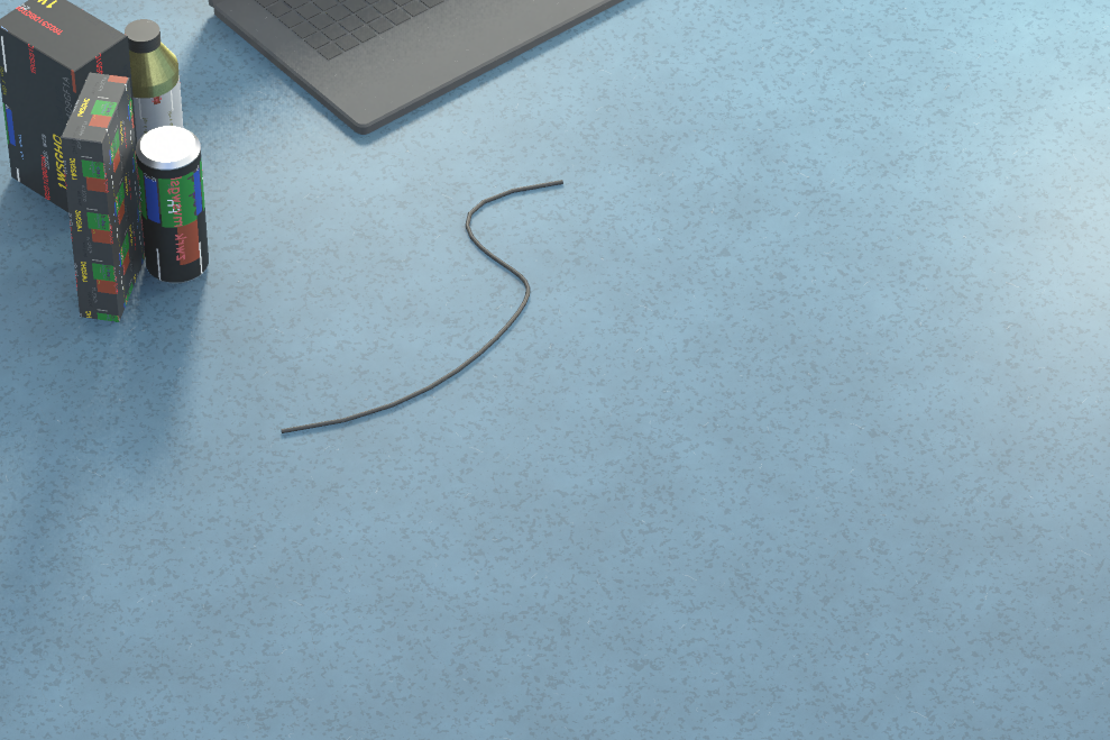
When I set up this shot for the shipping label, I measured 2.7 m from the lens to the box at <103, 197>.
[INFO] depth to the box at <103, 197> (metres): 2.7
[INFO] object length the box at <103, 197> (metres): 0.2
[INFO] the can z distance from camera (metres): 2.8
